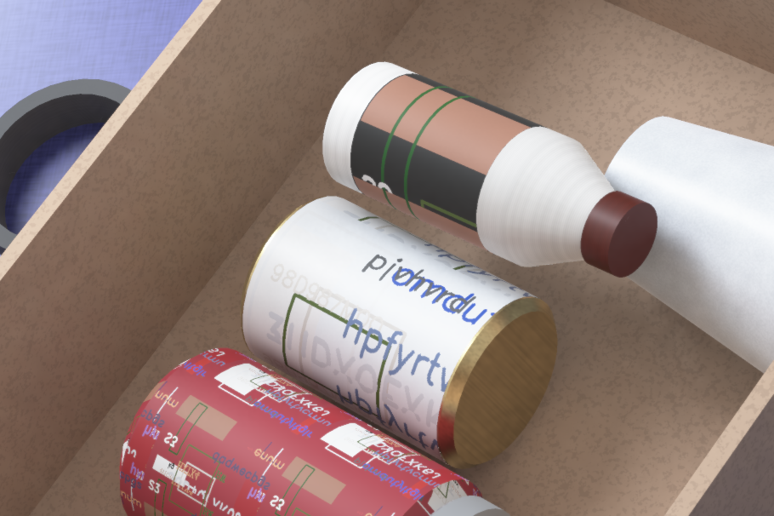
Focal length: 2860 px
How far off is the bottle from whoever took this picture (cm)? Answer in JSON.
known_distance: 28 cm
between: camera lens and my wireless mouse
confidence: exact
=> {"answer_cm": 108.4}
